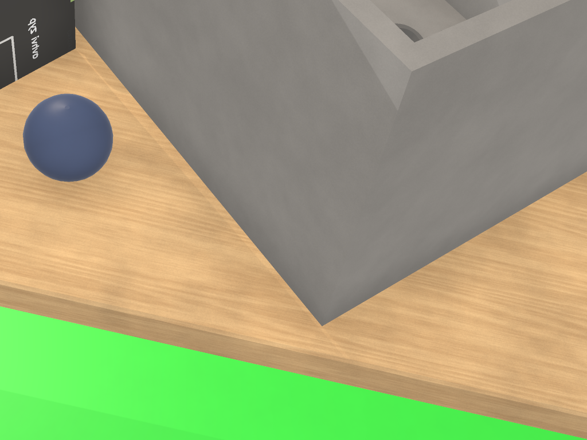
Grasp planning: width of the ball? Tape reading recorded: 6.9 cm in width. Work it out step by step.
Real size ≈ 6.9 cm (as stated)
No estimate is needed, so the answer is 6.9 cm.
